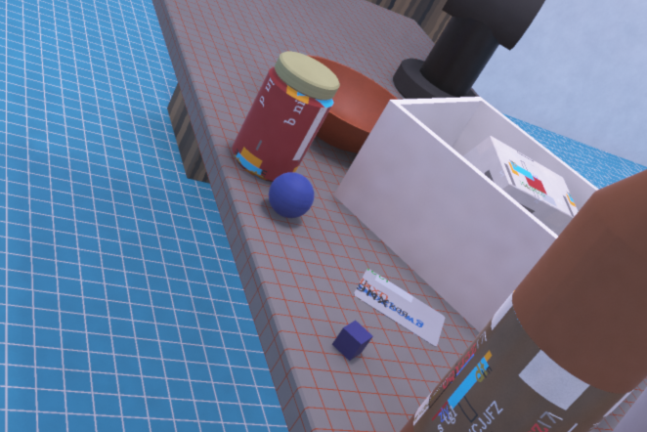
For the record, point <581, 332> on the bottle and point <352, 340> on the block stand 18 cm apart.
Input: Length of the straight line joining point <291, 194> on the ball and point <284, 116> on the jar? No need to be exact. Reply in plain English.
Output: It comes to 6 cm.
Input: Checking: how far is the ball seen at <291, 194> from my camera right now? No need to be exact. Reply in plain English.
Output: The camera is 58 cm from the ball seen at <291, 194>.
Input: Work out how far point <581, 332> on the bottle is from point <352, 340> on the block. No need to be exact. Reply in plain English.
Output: According to the information above, 18 cm.
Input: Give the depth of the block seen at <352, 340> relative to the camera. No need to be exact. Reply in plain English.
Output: 49 cm.
